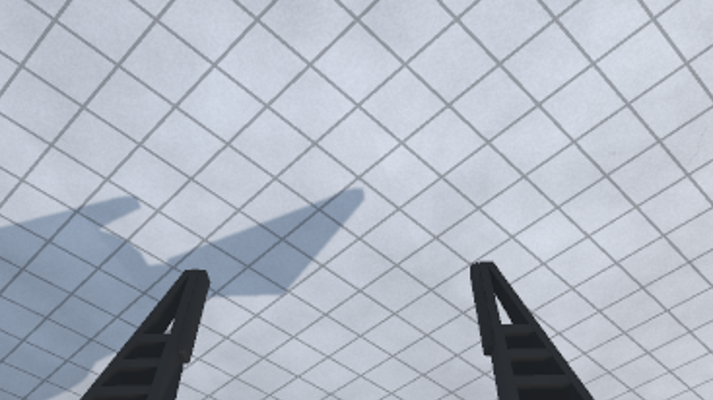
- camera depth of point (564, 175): 7.1 inches
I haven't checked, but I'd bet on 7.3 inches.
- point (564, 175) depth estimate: 7.1 inches
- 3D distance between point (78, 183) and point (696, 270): 8.1 inches
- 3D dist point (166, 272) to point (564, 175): 5.3 inches
